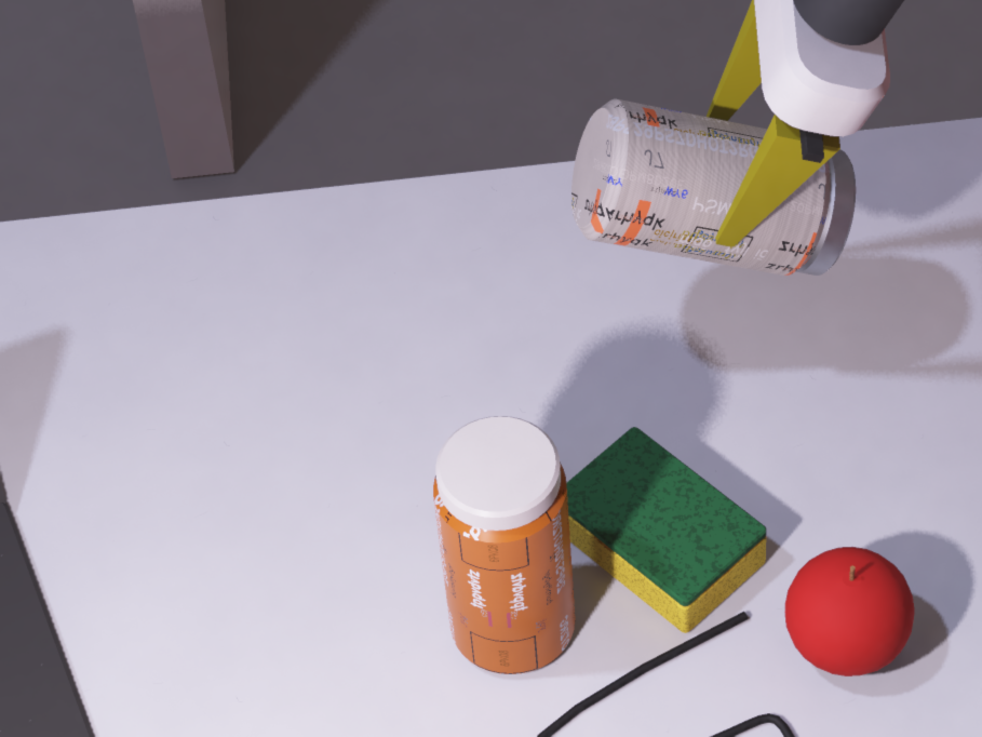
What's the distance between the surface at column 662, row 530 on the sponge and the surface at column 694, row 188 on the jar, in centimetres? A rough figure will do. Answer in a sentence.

The Euclidean distance from the surface at column 662, row 530 on the sponge to the surface at column 694, row 188 on the jar measures 18 cm.

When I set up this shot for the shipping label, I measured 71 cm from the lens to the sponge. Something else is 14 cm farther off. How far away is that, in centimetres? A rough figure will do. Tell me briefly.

It works out to 85 cm.

